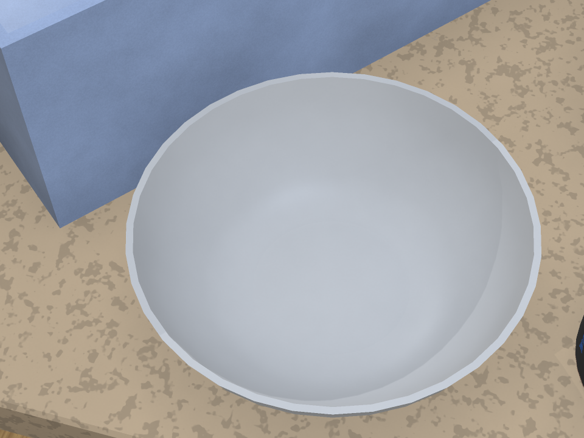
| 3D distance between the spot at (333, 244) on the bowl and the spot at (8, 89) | 160 mm. |
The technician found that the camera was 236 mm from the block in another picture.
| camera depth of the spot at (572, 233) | 516 mm. |
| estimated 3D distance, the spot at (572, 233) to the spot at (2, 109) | 267 mm. |
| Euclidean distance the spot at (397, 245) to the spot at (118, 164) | 134 mm. |
